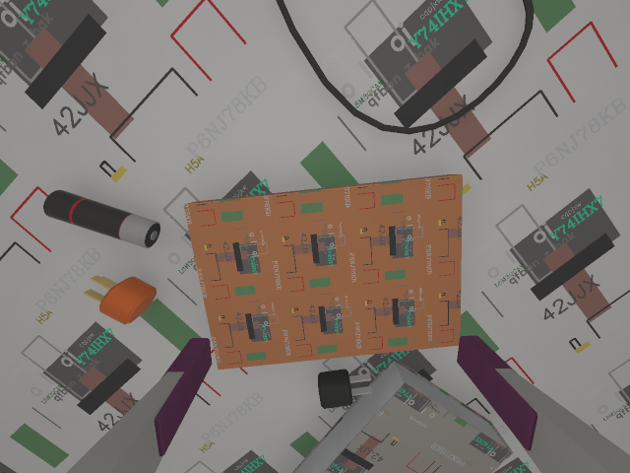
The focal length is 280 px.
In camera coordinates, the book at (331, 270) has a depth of 20.3 cm.
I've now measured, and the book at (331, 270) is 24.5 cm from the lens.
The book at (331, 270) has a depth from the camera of 24.5 cm.
